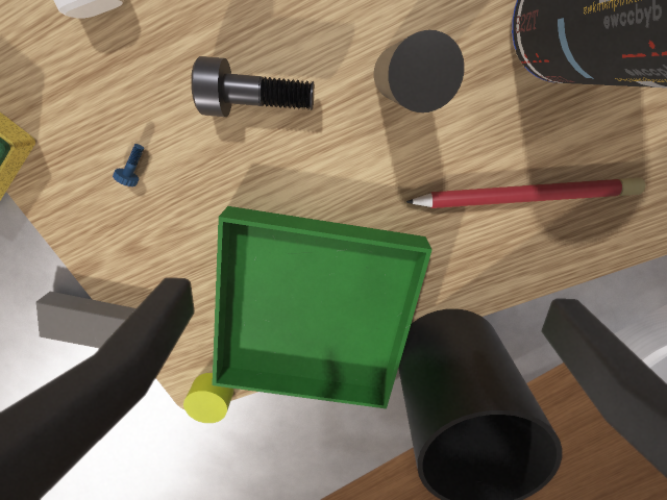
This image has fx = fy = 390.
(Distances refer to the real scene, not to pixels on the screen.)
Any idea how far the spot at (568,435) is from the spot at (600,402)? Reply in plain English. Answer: Roughly 195.4 cm in a straight line.
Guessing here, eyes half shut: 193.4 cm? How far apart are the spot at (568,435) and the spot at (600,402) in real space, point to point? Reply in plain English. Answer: Around 195.4 cm.
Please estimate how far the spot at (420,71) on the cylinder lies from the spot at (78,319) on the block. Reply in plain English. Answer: ~28 cm
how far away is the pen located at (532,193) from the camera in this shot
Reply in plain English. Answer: I'd say 24.4 cm.
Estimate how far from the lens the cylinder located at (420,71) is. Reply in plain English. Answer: The cylinder located at (420,71) sits about 15.4 cm away.
